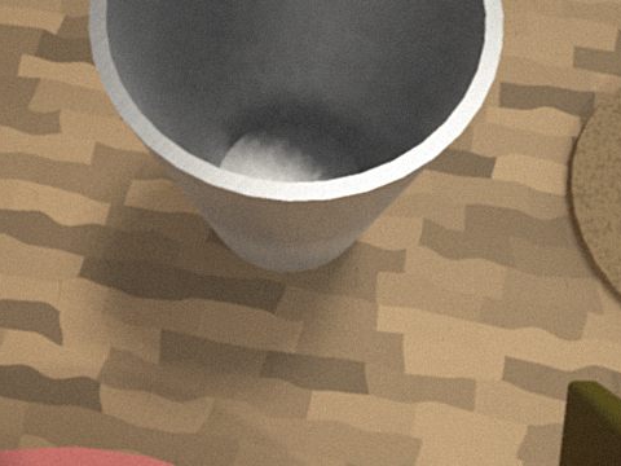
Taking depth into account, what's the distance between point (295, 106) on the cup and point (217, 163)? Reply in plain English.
I'd say 30 millimetres.
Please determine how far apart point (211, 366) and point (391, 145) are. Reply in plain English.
The distance is about 82 millimetres.
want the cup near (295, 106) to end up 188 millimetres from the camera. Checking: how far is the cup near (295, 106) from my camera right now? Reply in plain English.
Somewhere near 201 millimetres.
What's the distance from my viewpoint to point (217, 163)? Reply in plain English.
201 millimetres from the camera.
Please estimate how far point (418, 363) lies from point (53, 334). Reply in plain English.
roughly 108 millimetres
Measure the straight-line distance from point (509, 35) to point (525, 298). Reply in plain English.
Around 92 millimetres, point to point.
